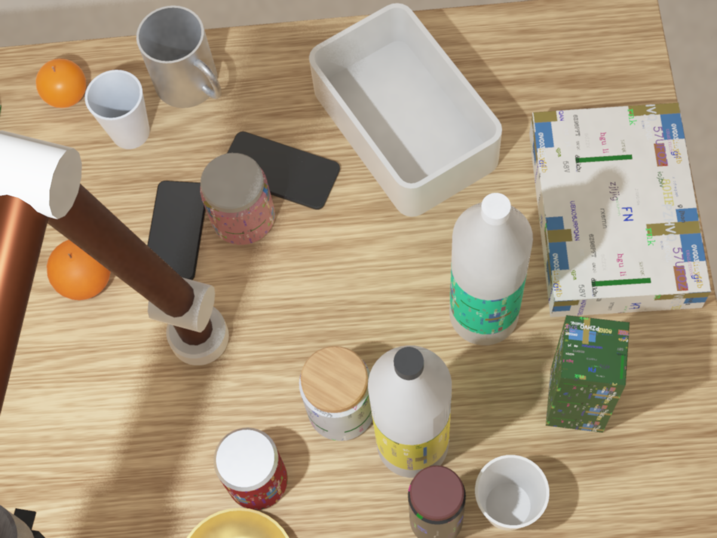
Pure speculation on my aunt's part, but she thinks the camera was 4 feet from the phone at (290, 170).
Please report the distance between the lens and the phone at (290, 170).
Roughly 5.4 feet

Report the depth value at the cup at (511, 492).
Roughly 4.8 feet

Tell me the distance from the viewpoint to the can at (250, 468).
Roughly 4.5 feet

